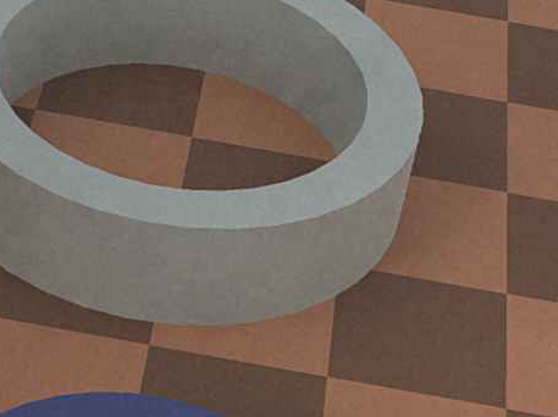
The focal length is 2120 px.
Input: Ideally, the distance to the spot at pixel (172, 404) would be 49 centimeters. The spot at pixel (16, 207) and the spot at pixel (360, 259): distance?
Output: Approximately 7 centimeters.
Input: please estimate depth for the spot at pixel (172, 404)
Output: Approximately 36 centimeters.
